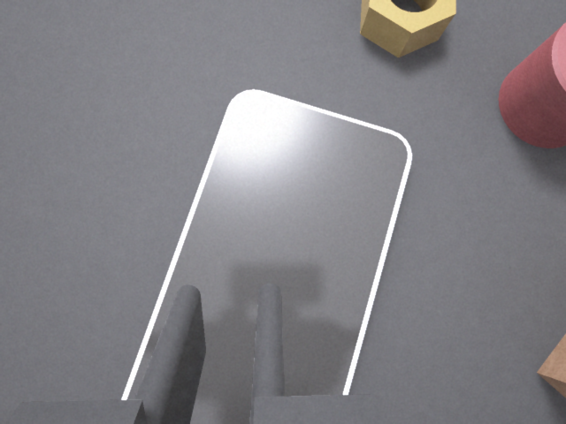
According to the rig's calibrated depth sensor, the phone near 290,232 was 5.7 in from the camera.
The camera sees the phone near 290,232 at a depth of 5.7 in.
